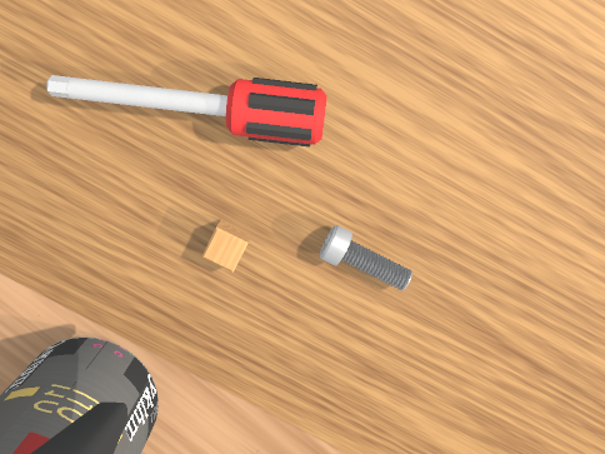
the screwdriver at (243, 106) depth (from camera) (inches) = 10.5
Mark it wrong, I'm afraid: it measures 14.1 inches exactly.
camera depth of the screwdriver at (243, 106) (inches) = 14.1
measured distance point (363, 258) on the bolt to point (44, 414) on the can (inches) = 8.3
